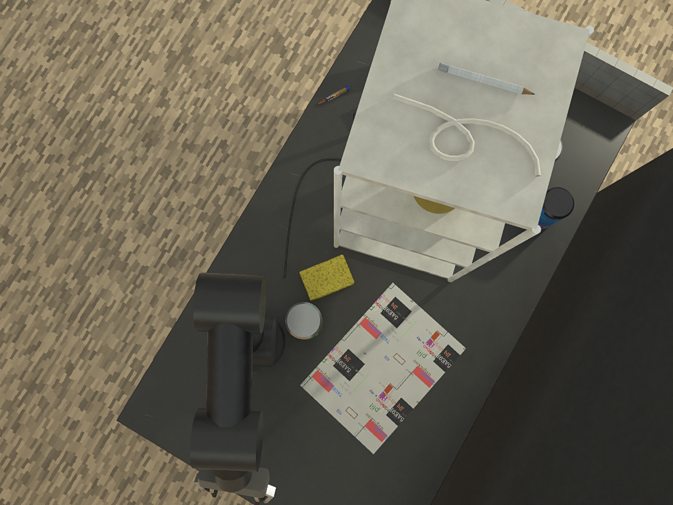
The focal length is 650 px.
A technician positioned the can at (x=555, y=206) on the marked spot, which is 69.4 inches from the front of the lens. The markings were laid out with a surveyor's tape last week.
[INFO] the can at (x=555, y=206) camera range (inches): 69.4
